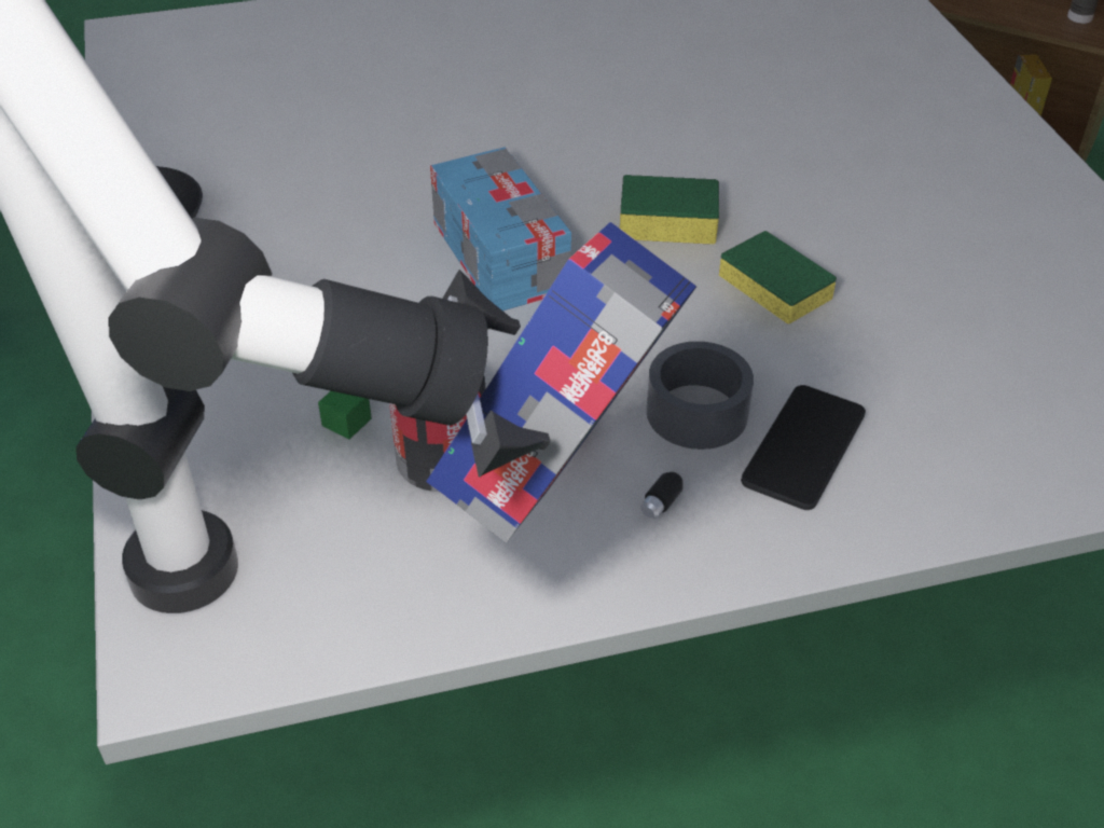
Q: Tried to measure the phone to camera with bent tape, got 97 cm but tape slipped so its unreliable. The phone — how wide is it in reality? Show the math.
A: Depth ≈ 121.1 cm
Edge pixels: (770, 428), (837, 464)
Apparent span = √((837 - 770)² + (464 - 428)²) = 76 px
Focal length ≈ 1320 px
Actual span = depth × apparent span / focal length = 121.1 × 76 / 1320 = 7.0 cm
